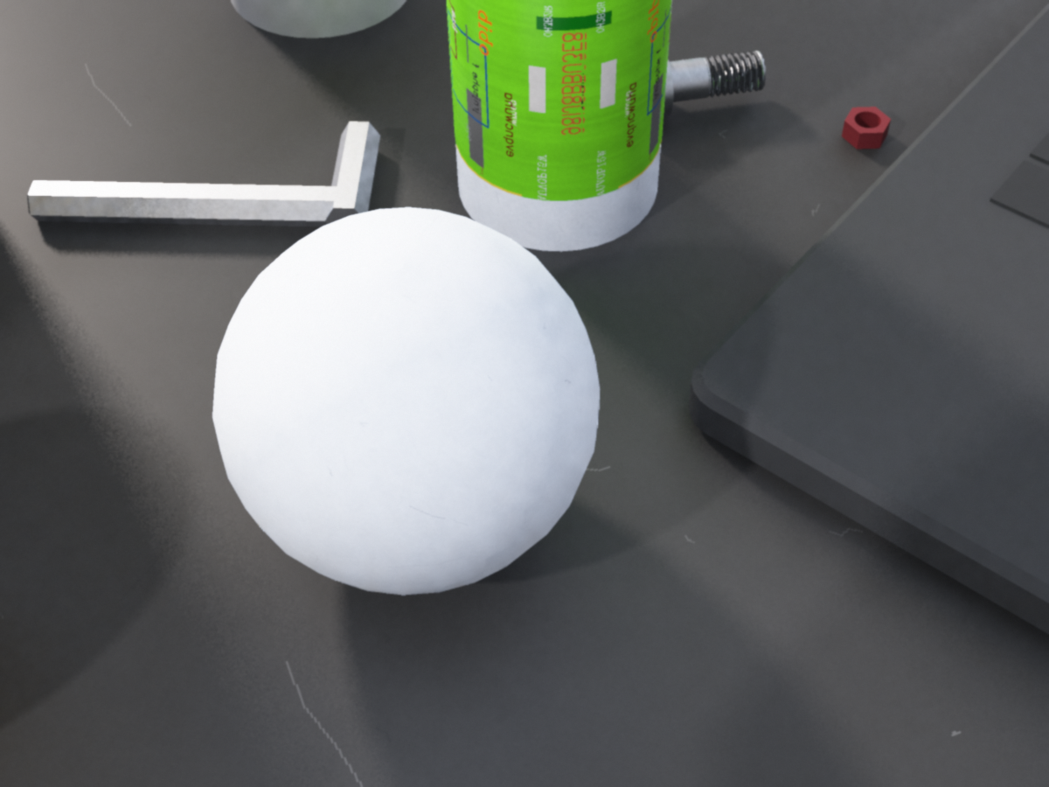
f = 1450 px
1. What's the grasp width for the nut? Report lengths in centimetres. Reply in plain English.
It measures about 1 cm.
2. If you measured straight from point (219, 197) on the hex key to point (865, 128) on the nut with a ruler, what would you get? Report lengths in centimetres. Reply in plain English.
Roughly 15.1 cm.
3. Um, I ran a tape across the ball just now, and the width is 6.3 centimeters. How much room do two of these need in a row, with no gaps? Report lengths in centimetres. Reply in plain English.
That comes to 12.6 cm.
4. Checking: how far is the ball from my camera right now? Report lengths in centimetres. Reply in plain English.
Depth: 21.9 cm.
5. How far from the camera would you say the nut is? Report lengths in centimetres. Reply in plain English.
34.1 cm.
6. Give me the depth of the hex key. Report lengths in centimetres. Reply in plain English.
It's 32.4 cm away.
